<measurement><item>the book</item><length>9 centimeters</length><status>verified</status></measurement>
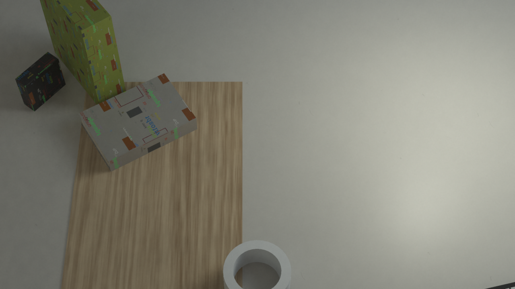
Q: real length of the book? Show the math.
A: Physical span ≈ 9.0 cm (from the question)
Answer: 9.0 cm
